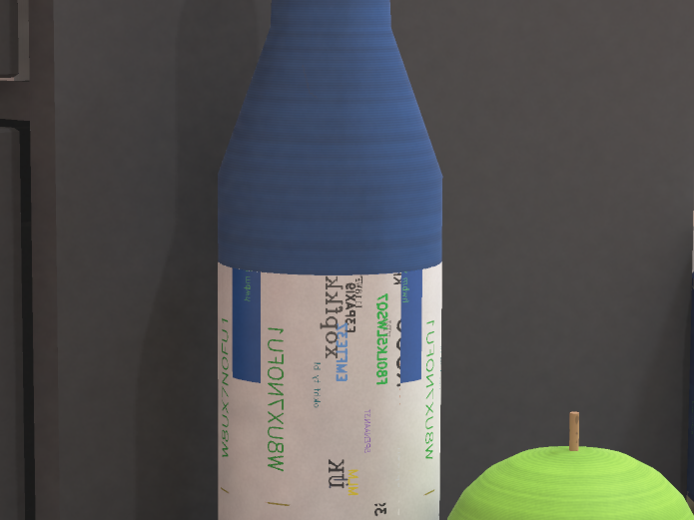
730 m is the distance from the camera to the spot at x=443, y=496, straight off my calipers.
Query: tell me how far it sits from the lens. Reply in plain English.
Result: Roughly 730 millimeters. The 730 m figure must have the wrong number or unit.
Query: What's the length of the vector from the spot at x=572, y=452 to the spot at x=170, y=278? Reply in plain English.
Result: About 119 millimeters.
